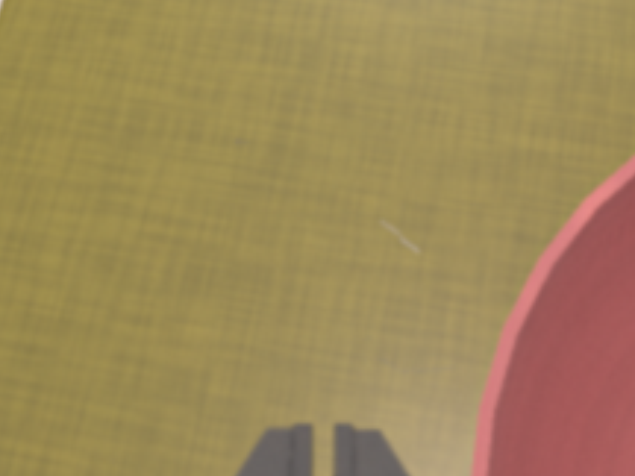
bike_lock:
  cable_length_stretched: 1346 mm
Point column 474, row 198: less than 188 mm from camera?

no

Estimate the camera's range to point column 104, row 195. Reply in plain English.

Point column 104, row 195 has a depth from the camera of 300 mm.

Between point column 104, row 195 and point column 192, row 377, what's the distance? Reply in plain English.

Going straight from point column 104, row 195 to point column 192, row 377 covers 64 mm.

